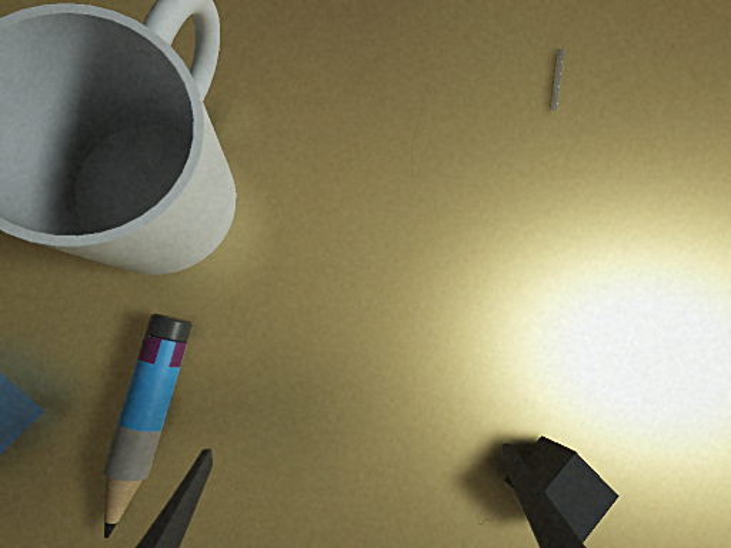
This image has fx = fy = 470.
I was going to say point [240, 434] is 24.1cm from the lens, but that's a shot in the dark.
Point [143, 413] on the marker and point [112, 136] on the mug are 12.7cm apart.
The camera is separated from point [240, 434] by 21.8cm.
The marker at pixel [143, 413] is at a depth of 19.6cm.
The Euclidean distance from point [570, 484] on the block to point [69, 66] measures 26.1cm.
